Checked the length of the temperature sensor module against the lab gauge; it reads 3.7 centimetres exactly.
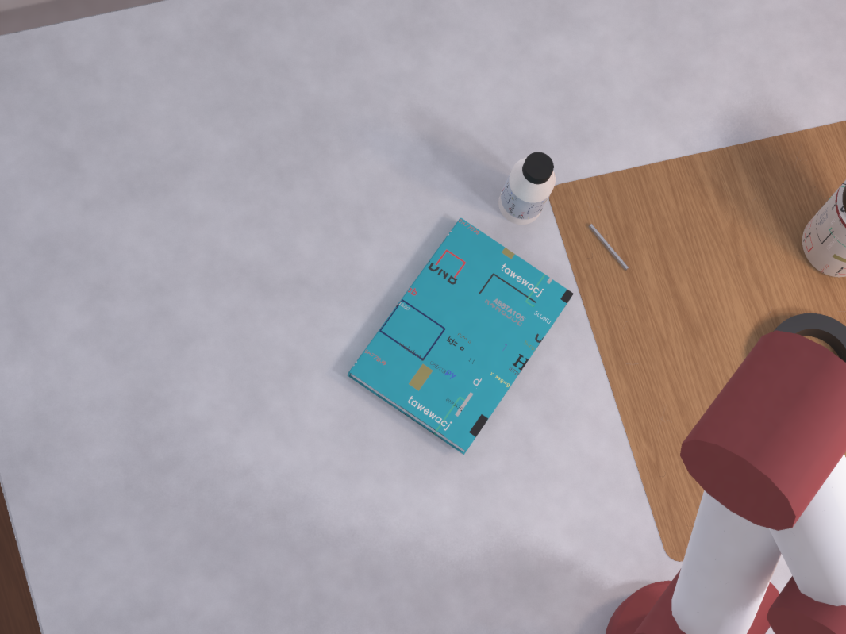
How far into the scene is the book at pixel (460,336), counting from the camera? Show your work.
Physical size ~ 20.9 cm
Edges: (405, 414), (515, 253)
Apparent size = sqrt((515 - 405)**2 + (414 - 253)**2) = 195 px
Focal length ~ 2020 px
Depth = focal length * physical size / apparent size = 2020 * 20.9 / 195 = 216.5 cm
